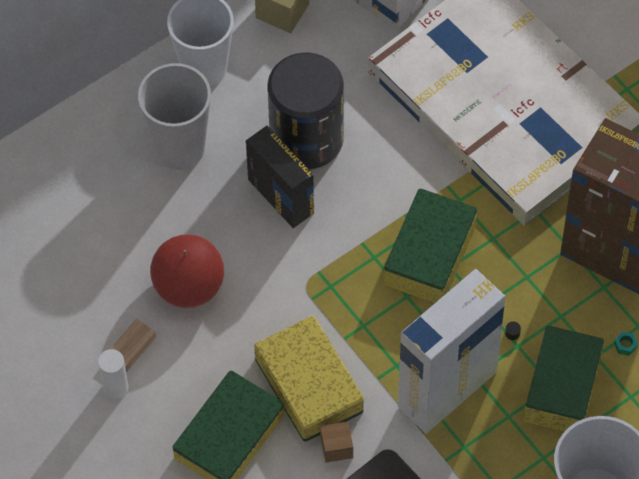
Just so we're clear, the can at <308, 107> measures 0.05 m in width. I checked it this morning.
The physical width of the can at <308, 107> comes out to 0.05 m.
